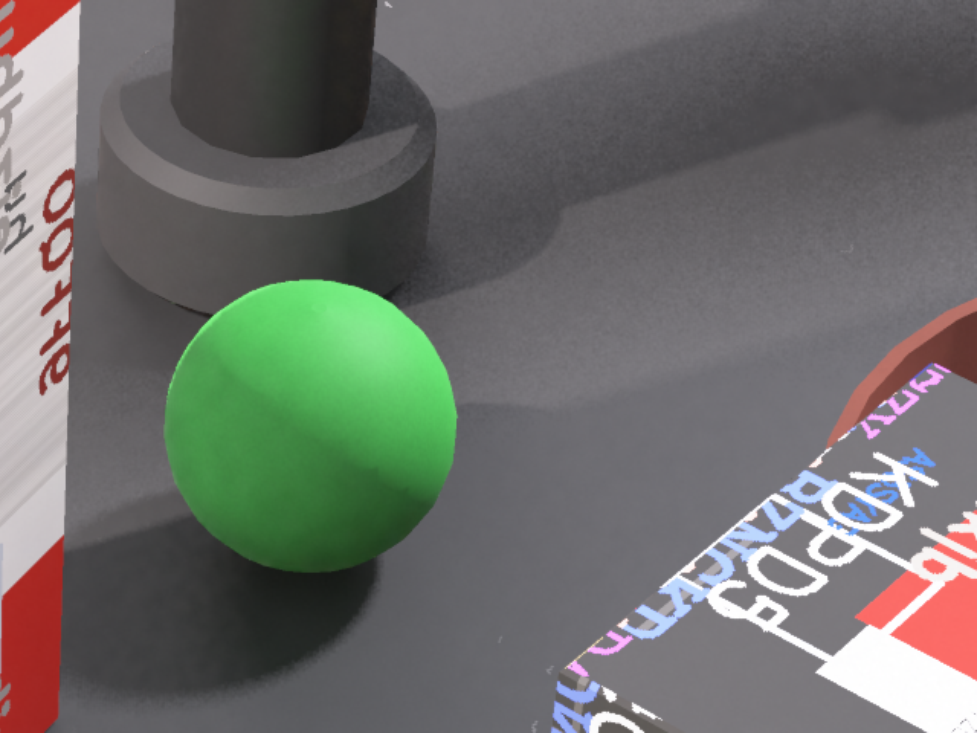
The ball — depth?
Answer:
31.6 inches.
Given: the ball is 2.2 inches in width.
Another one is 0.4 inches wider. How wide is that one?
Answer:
2.6 inches.
